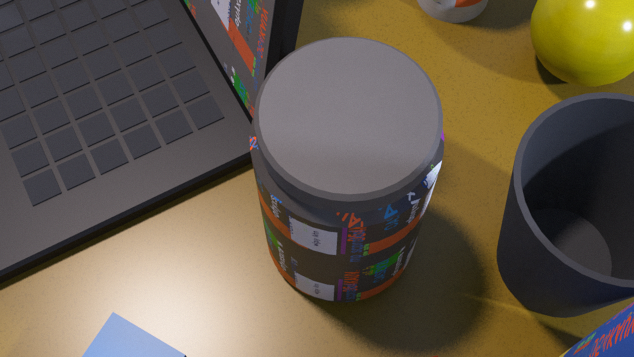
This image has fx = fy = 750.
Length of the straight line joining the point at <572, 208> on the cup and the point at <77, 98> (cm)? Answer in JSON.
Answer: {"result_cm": 27.7}
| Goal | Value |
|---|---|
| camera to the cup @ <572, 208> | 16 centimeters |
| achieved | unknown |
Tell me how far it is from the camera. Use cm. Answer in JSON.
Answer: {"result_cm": 39.8}
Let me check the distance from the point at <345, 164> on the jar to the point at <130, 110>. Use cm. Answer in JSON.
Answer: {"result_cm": 18.6}
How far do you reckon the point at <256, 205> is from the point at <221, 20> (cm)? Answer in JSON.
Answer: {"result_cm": 9.9}
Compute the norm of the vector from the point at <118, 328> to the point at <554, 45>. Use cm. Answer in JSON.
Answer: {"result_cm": 26.5}
